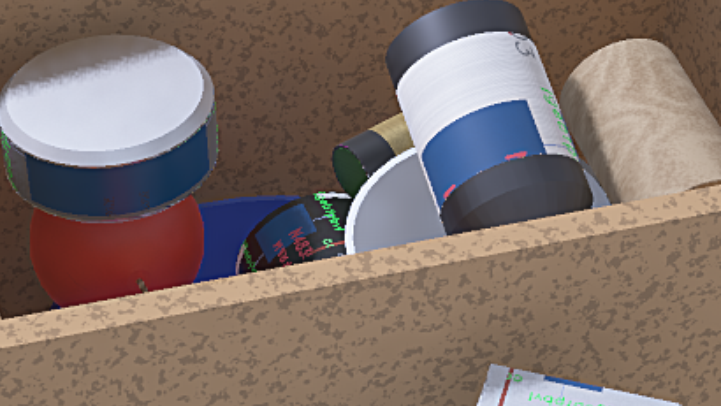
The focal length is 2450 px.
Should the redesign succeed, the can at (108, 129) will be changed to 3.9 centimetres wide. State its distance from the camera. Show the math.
Physical size ~ 8.2 cm
Opposite edges: (0, 137), (214, 120)
Size in the image = sqrt((214 - 0)**2 + (137 - 120)**2) = 215 px
Depth = focal length * physical size / size in the image = 2450 * 8.2 / 215 = 93.4 cm
